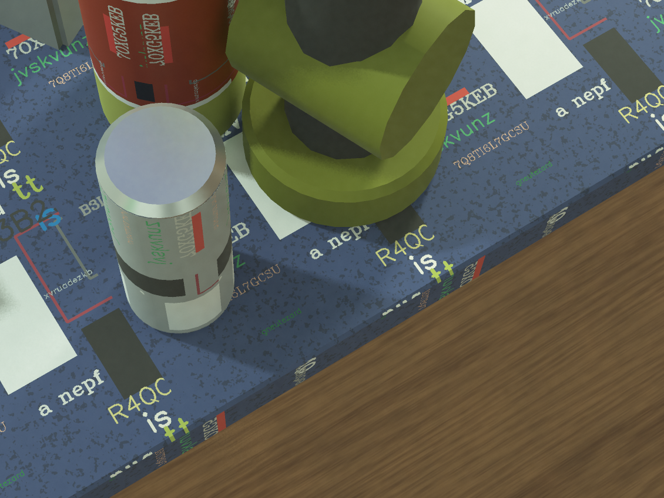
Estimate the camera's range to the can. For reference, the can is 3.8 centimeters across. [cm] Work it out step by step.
Actual size = 3.8 cm (given)
Endpoints: (110, 232), (228, 203)
Size in the image = sqrt((228 - 110)^2 + (232 - 203)^2) = 122 px
Focal length ≈ 1440 px
Depth = focal length * actual size / size in the image = 1440 * 3.8 / 122 = 44.9 cm
